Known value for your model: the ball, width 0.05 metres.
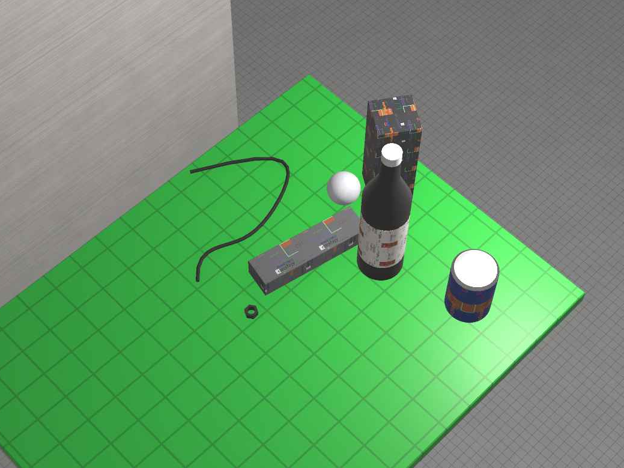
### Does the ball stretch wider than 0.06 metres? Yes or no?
no

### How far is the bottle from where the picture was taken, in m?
1.65 metres

